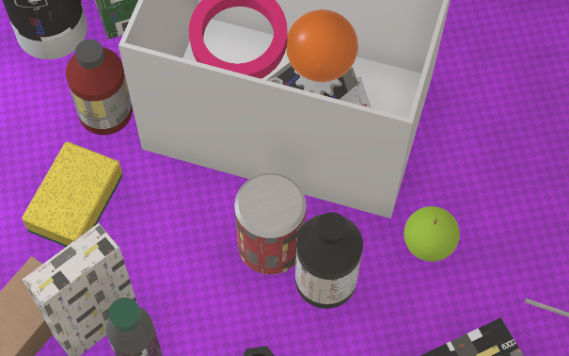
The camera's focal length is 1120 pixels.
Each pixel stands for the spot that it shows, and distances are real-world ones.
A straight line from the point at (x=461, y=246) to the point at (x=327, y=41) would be 0.281 m long.
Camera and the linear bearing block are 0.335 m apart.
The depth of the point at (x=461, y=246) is 1.254 m.
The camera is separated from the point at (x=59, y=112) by 1.326 m.
